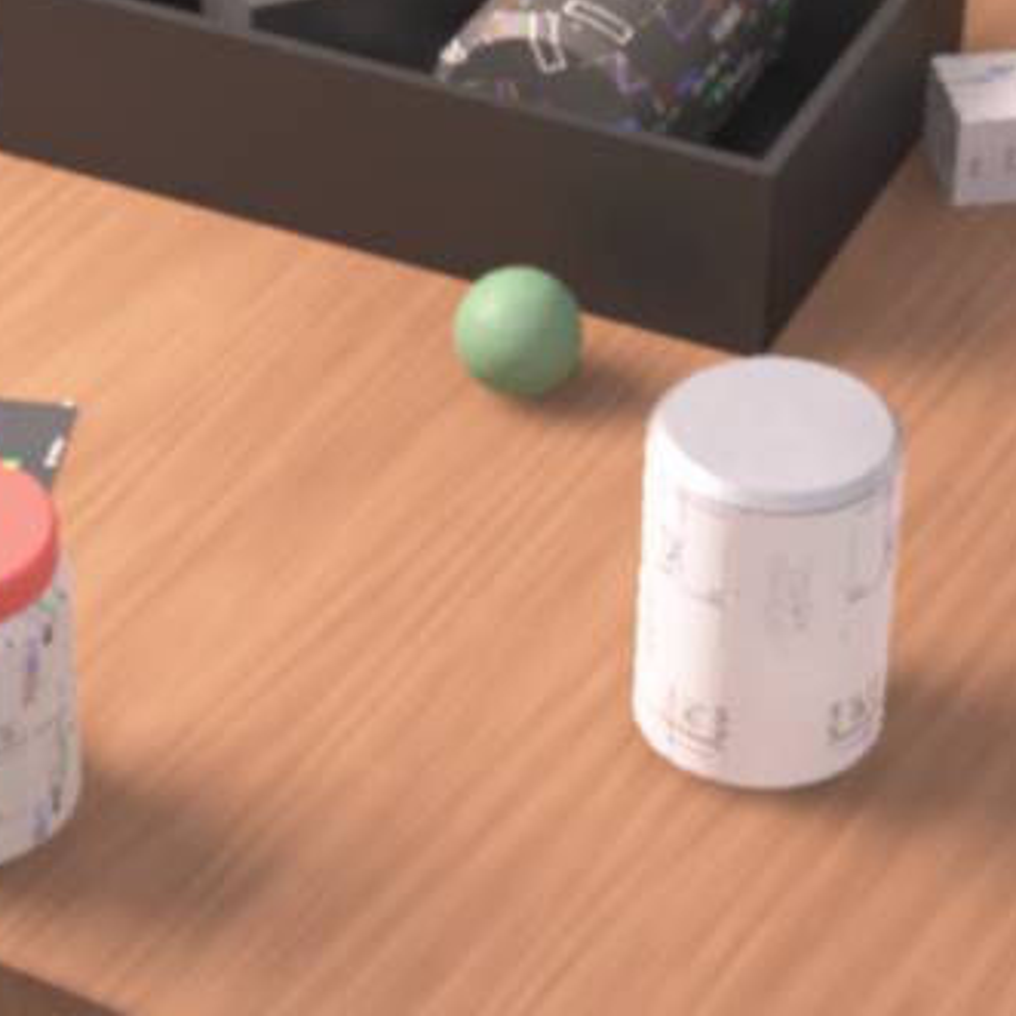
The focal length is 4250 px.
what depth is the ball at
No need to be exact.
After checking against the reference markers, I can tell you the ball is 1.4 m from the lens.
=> The depth is 1.4 m.
